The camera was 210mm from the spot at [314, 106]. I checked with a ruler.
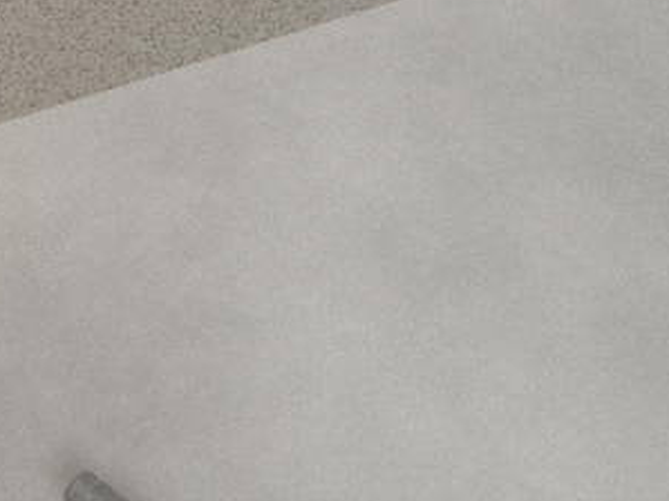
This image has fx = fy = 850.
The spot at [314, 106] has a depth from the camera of 210mm.
